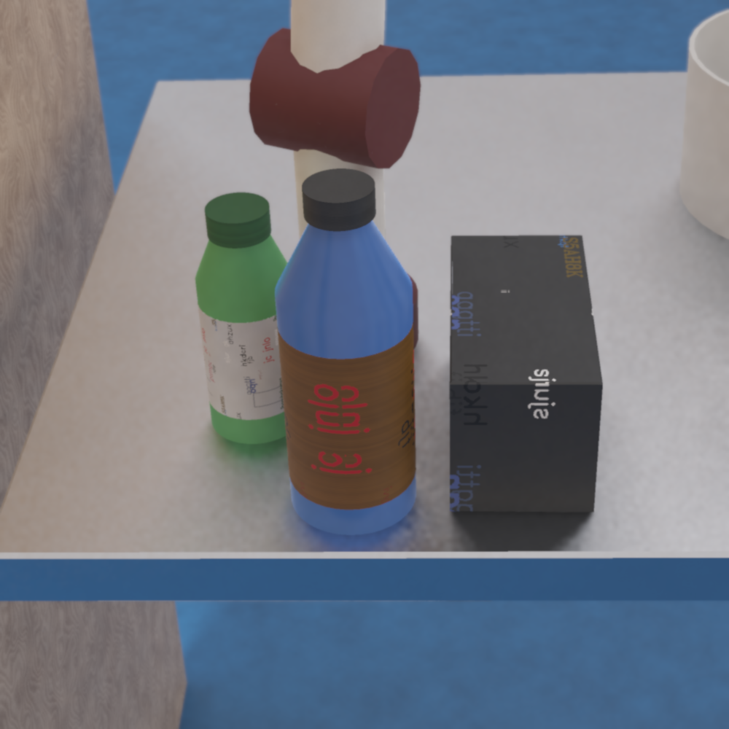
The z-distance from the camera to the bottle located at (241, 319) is 68.5 centimetres.
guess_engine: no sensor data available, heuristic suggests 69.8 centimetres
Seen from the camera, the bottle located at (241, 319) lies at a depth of 68.5 centimetres.
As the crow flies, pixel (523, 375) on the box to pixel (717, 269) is 25.4 centimetres.
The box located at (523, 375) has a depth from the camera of 64 centimetres.
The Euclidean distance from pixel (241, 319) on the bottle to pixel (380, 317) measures 10 centimetres.
